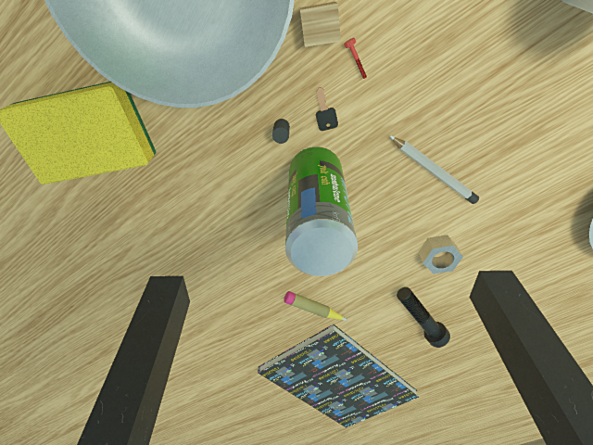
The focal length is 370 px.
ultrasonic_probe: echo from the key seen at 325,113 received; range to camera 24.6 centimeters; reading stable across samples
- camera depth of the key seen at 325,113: 24.6 centimeters
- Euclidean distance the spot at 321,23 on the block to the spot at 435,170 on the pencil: 12.8 centimeters
